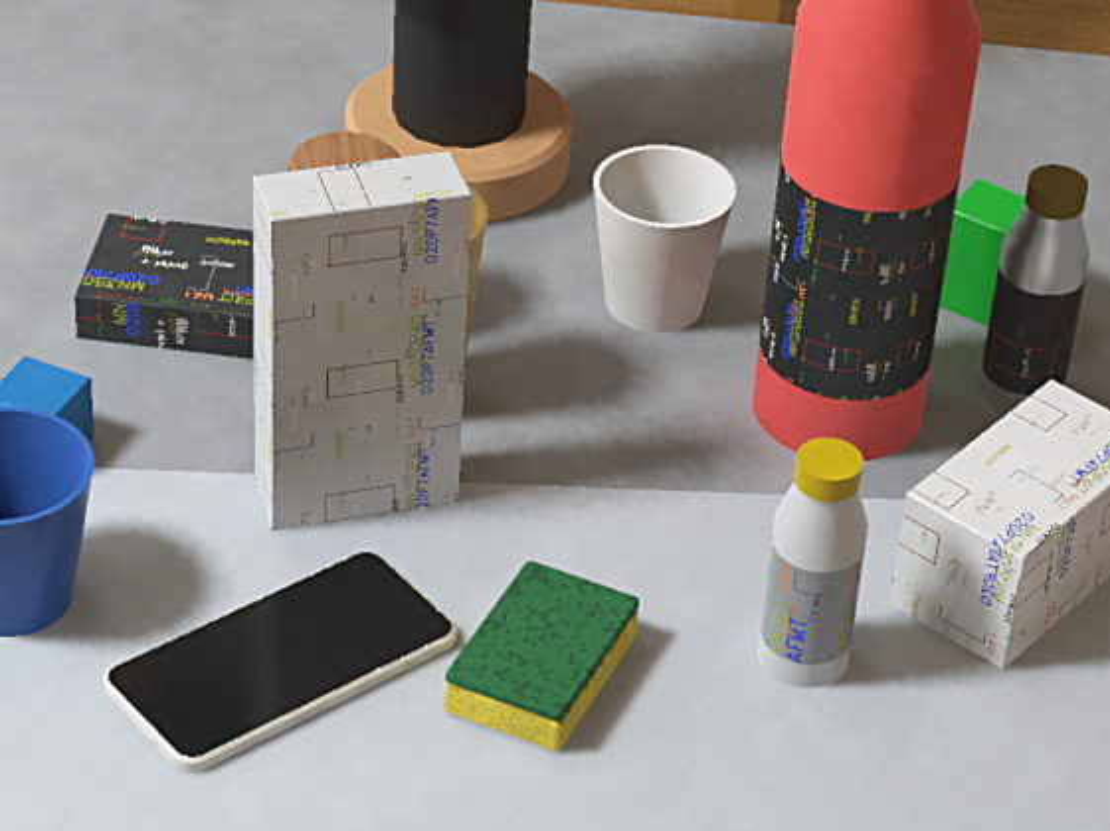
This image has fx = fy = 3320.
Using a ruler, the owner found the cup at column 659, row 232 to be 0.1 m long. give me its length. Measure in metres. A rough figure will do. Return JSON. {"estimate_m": 0.1}
